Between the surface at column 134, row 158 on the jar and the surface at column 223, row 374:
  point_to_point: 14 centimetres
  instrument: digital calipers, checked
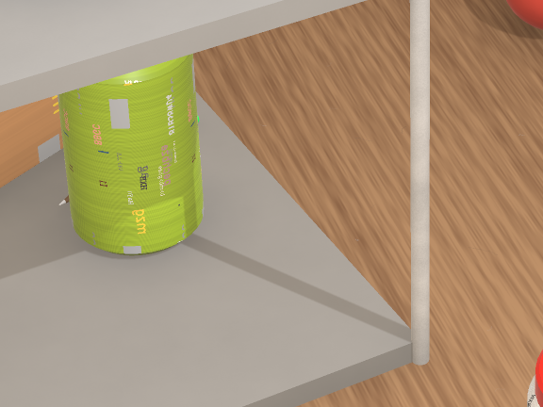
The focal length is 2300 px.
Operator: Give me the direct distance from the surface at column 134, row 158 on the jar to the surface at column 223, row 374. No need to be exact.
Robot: I get 14 centimetres.
